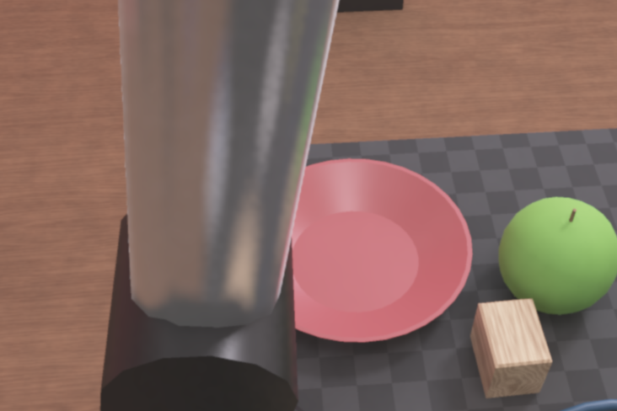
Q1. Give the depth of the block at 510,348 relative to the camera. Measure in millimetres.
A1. Somewhere near 490 millimetres.

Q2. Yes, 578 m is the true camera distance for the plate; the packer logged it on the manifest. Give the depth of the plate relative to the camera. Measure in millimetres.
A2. Roughly 578 millimetres. The 578 m figure must have the wrong number or unit.

